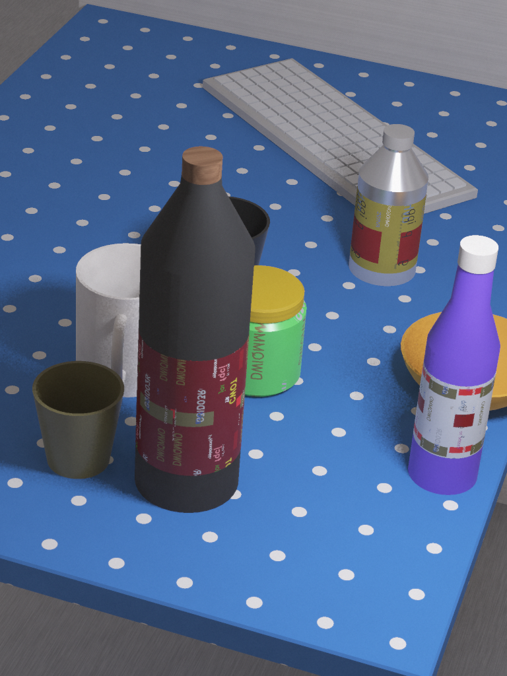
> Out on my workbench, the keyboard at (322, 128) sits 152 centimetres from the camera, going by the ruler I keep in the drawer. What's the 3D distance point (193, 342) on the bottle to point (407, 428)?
23 centimetres.
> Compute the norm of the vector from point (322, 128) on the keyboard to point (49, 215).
28 centimetres.
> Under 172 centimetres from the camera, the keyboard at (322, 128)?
Yes.
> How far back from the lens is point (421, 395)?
111 centimetres.
